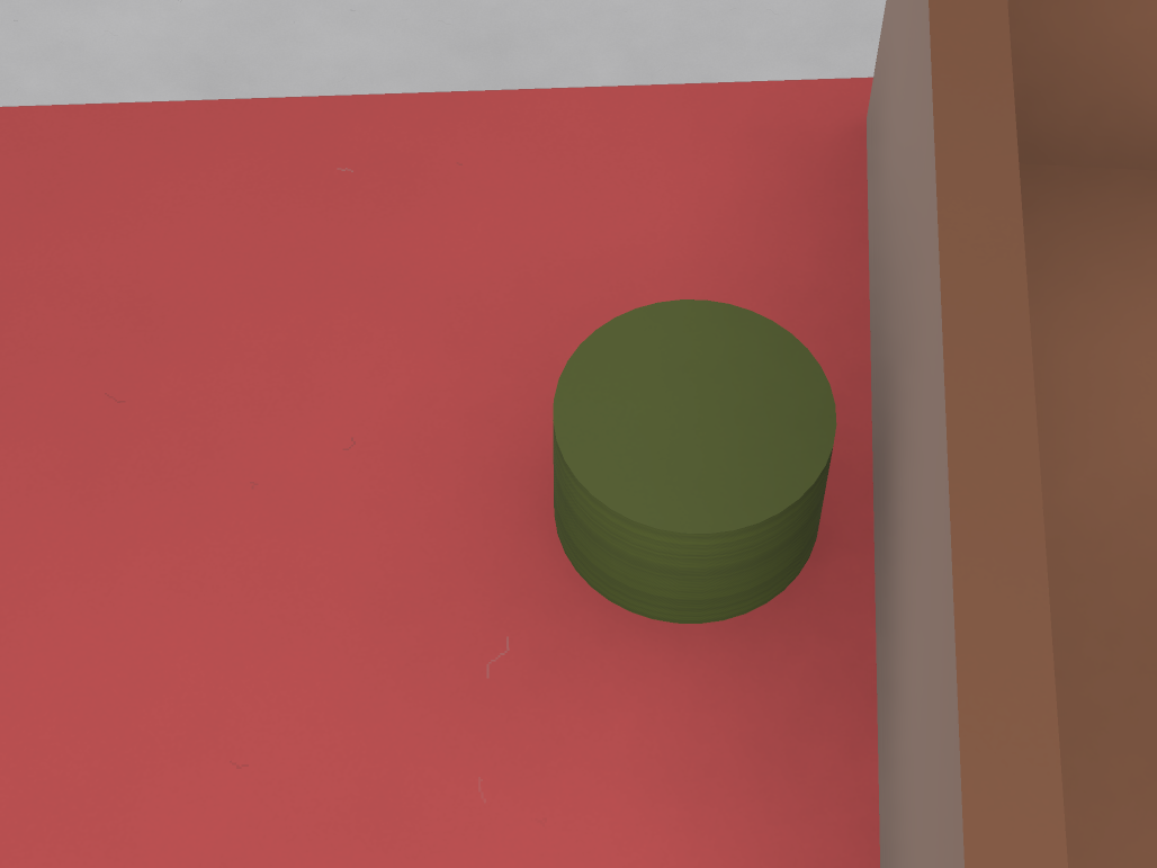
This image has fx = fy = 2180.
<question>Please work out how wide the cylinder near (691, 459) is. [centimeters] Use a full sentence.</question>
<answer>The cylinder near (691, 459) measures 4.2 centimeters across.</answer>
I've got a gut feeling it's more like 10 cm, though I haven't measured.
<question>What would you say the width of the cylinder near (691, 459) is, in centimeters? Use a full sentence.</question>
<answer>The span of the cylinder near (691, 459) from edge to edge is 4.2 centimeters.</answer>
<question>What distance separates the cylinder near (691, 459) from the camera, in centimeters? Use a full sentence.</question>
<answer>The cylinder near (691, 459) sits 32.8 centimeters from the camera.</answer>
